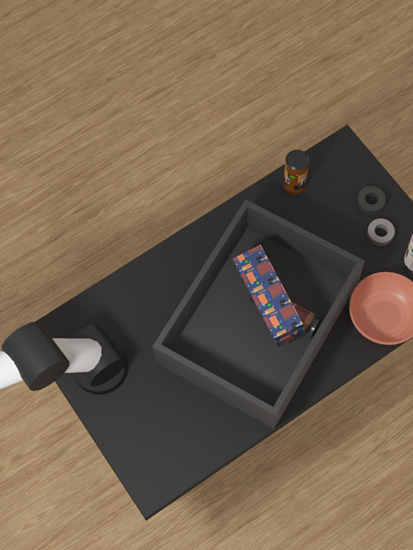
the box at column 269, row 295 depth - 2.29 metres
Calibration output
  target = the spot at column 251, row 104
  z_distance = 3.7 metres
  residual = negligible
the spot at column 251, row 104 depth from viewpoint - 3.7 metres
